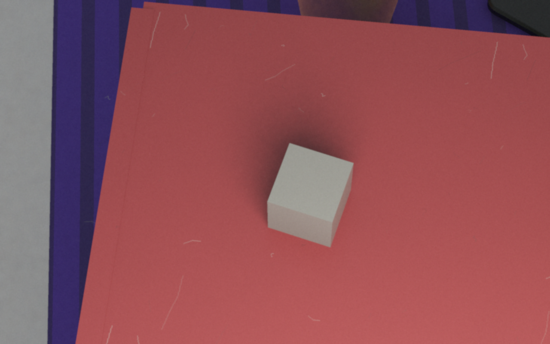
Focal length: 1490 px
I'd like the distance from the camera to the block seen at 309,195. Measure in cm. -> 54.5 cm.
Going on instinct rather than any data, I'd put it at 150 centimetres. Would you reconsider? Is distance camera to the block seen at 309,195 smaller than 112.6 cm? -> Yes.
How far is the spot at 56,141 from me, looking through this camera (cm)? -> 99.8 cm.
